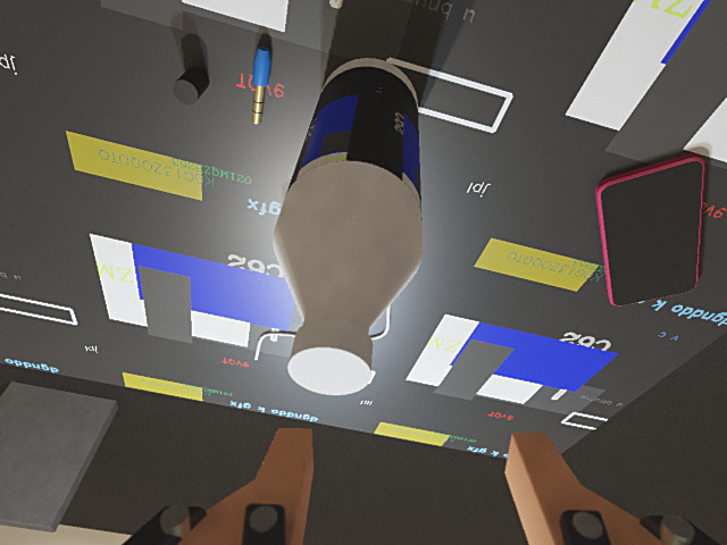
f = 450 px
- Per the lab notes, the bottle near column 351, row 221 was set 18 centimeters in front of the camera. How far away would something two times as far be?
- 36 centimeters.
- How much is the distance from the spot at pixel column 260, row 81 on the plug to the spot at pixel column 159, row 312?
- 30.6 centimeters.
